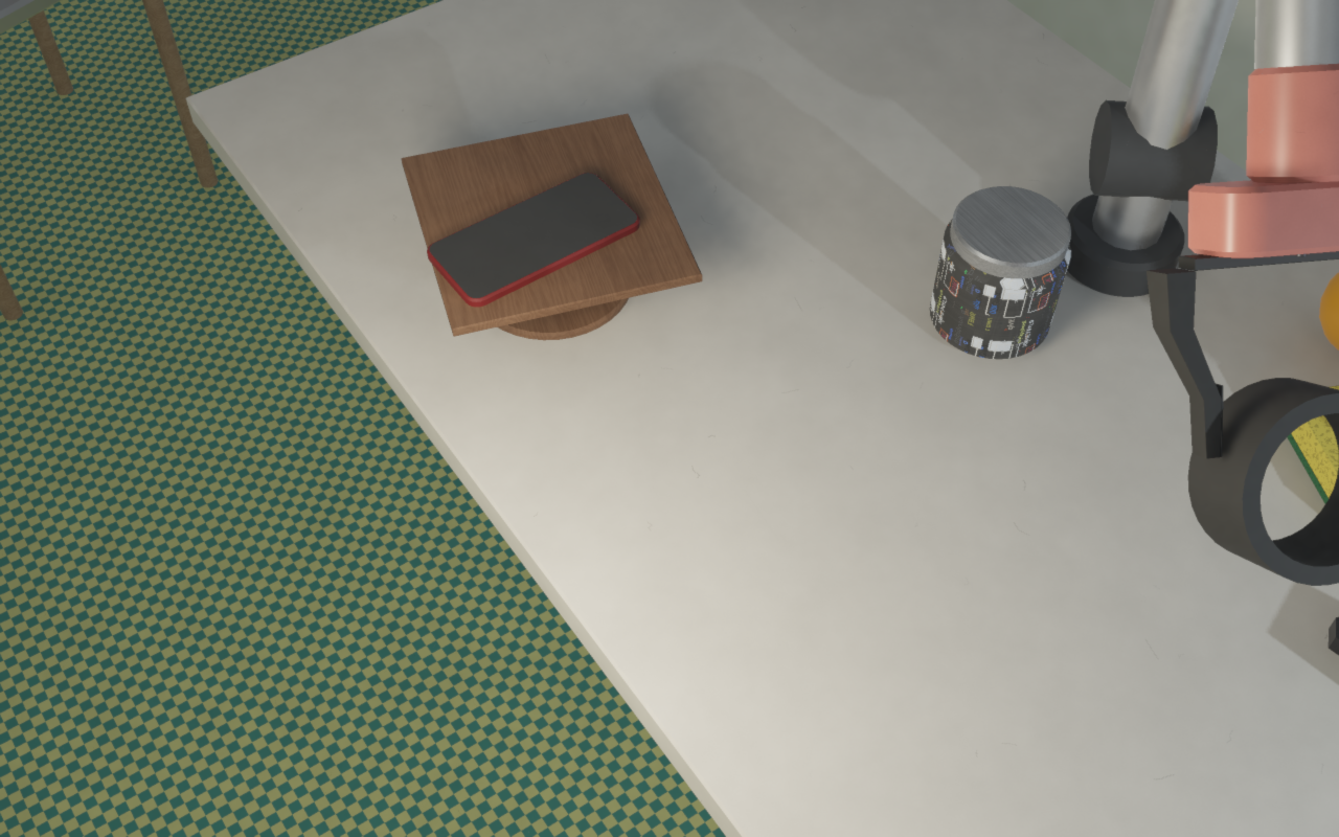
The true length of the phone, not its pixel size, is 143 millimeters.
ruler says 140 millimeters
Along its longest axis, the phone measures 140 millimeters.
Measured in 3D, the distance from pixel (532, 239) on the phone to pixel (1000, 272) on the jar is 319 millimeters.
